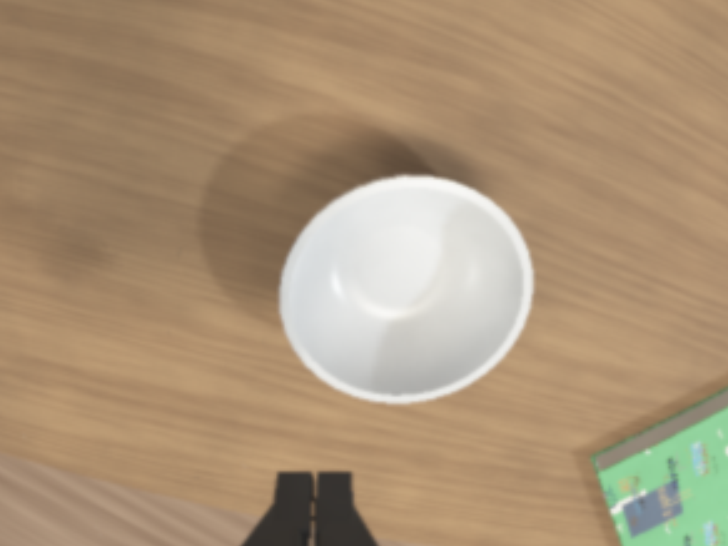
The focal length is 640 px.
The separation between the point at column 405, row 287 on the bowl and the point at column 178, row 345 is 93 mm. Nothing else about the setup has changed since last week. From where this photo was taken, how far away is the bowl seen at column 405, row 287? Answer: 240 mm
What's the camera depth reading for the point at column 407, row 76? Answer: 209 mm
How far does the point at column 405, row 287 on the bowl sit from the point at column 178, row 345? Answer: 93 mm
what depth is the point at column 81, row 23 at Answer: 191 mm
